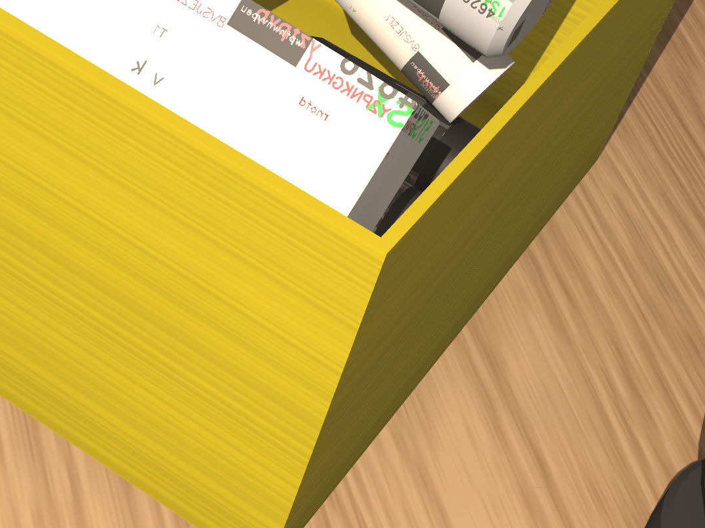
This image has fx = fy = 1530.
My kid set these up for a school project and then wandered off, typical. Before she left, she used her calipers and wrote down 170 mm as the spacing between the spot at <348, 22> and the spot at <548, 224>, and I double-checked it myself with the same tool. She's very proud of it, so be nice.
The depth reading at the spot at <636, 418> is 705 mm.
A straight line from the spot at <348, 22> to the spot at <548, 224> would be 170 mm long.
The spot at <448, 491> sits 649 mm from the camera.
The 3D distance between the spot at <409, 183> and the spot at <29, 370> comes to 217 mm.
